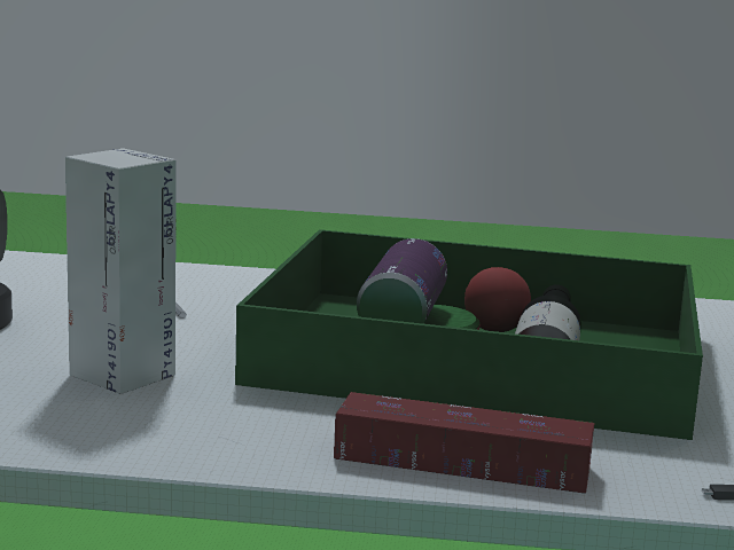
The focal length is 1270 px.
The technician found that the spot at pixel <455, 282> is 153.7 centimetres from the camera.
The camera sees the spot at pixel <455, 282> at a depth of 153.7 centimetres.
